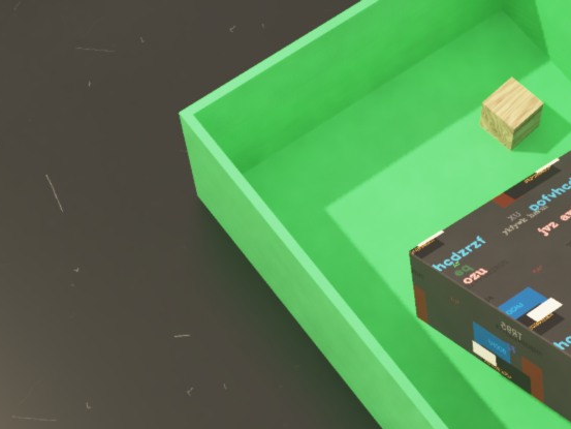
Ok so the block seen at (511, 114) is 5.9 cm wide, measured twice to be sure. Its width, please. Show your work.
True span = 5.9 cm (as stated)
So the width is 5.9 cm.
